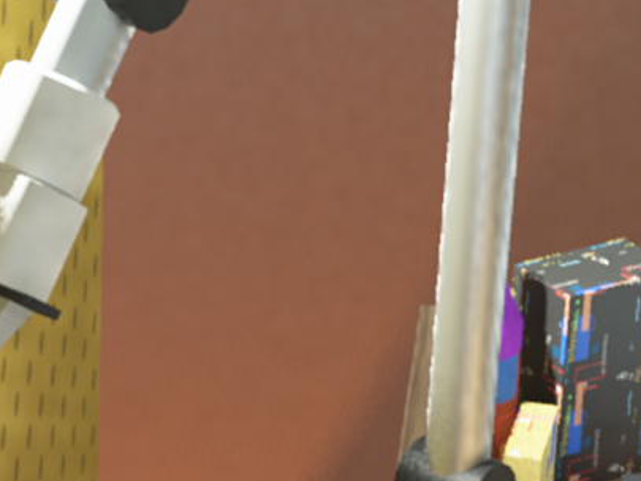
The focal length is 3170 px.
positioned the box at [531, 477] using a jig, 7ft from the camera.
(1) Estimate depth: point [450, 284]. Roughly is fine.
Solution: 7ft
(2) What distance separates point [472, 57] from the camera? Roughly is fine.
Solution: 6ft
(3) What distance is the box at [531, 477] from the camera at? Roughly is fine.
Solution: 7ft
